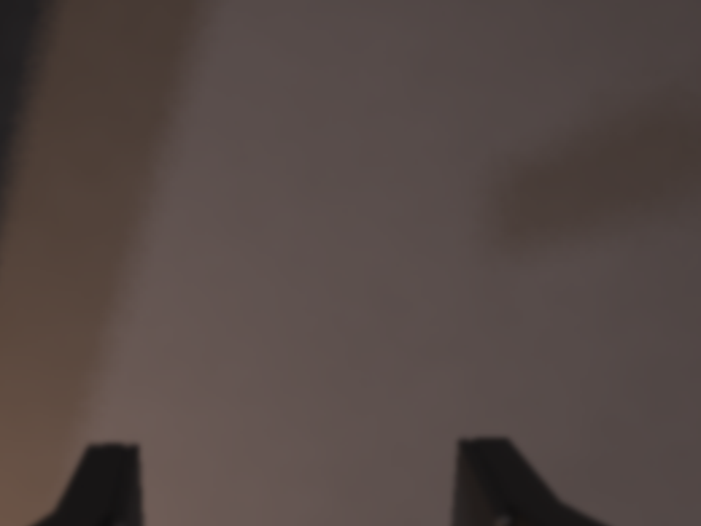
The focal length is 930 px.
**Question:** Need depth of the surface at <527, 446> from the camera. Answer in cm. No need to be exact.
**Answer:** 25

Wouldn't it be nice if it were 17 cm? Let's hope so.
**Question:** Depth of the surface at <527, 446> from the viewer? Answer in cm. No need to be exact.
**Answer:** 25

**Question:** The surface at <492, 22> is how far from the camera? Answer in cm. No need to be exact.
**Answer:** 22

